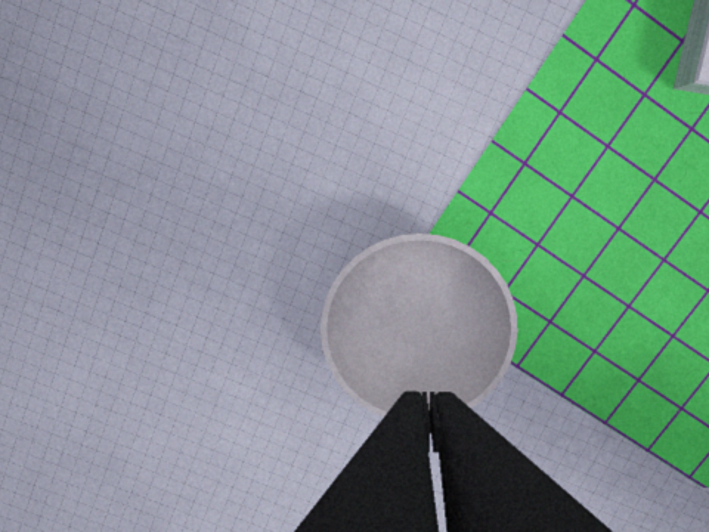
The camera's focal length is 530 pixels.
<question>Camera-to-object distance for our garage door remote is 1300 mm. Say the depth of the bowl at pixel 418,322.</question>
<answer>Estimated at 273 mm.</answer>
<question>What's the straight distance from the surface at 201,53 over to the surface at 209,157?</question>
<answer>roughly 49 mm</answer>
